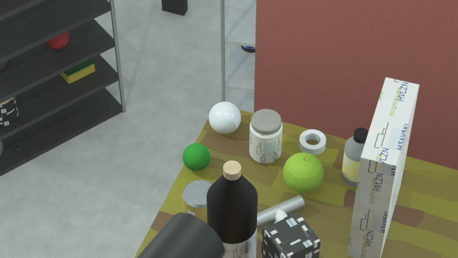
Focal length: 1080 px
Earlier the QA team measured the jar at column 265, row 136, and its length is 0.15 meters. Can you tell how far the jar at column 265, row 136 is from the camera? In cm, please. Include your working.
True size = 15.0 cm (your figure)
Opposite edges: (265, 163), (266, 109)
Apparent size = sqrt((266 - 265)^2 + (163 - 109)^2) = 54 px
Depth = focal length * true size / apparent size = 1080 * 15.0 / 54 = 300.0 cm
